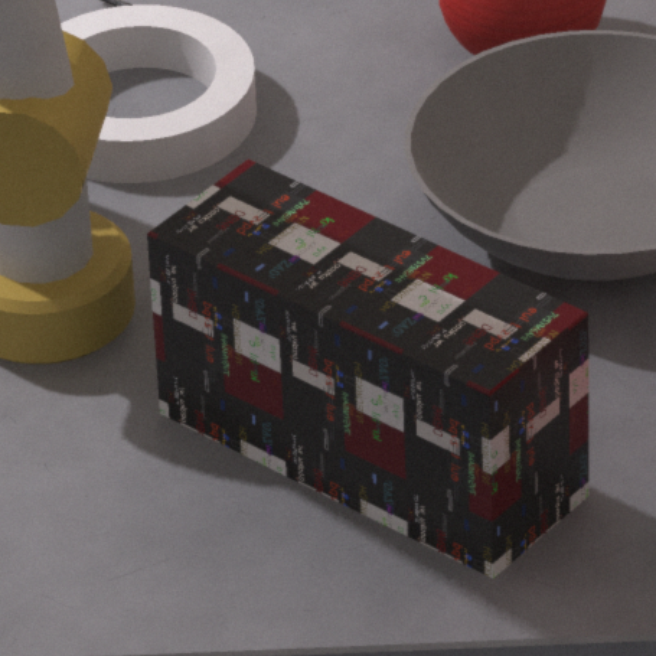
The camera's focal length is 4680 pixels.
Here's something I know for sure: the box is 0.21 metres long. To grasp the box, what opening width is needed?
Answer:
0.12 metres
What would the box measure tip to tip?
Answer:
0.21 metres
